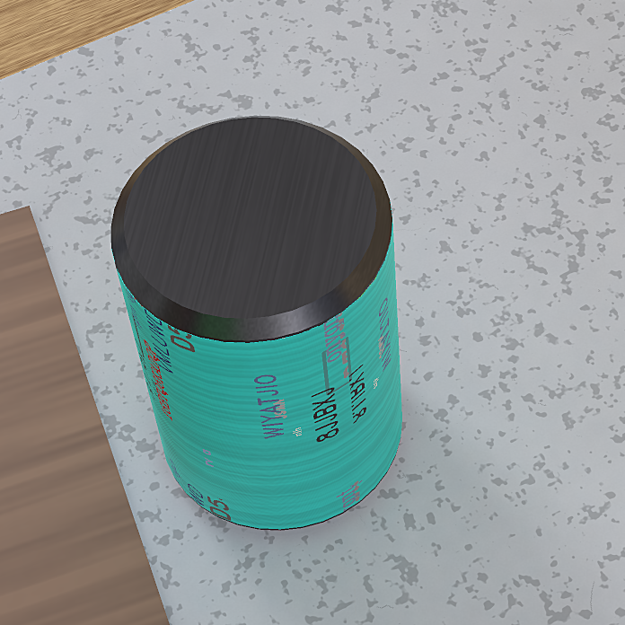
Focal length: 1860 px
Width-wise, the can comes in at 7.1 centimetres.
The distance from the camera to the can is 46.8 centimetres.
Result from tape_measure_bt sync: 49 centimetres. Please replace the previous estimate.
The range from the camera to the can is 49 centimetres.
